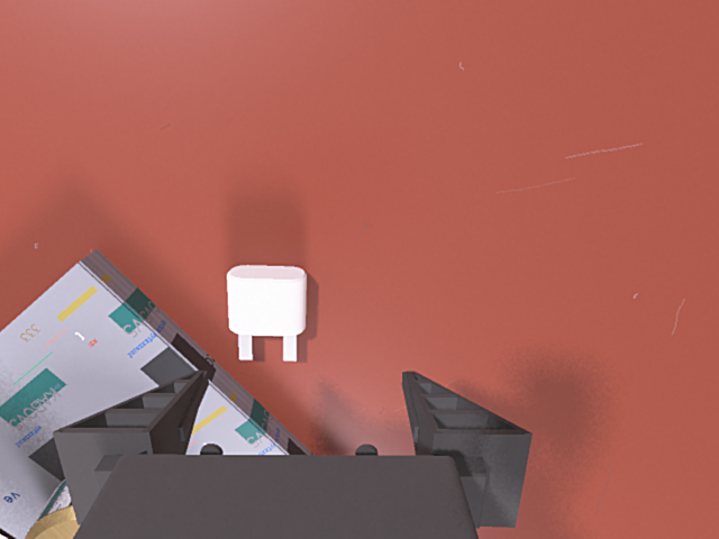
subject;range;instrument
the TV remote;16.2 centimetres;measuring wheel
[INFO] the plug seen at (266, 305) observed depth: 21.9 centimetres
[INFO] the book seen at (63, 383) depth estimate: 22.9 centimetres
